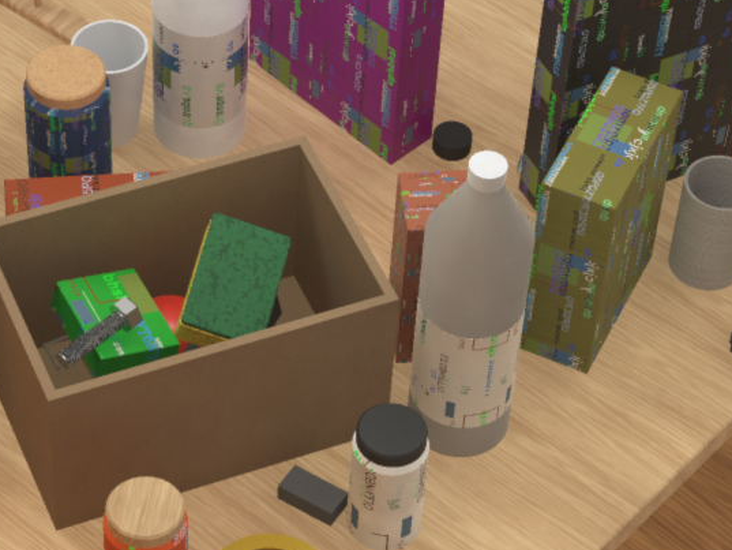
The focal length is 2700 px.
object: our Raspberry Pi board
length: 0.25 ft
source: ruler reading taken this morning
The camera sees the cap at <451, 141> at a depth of 8 ft.
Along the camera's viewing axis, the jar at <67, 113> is 8 ft out.
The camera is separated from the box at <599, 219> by 7 ft.
